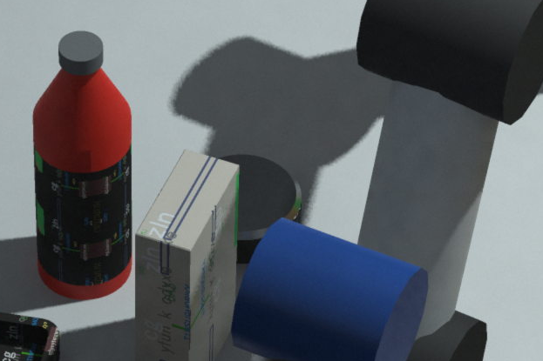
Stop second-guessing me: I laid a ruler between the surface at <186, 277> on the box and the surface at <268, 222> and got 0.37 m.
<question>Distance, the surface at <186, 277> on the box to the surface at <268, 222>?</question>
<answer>0.37 m</answer>
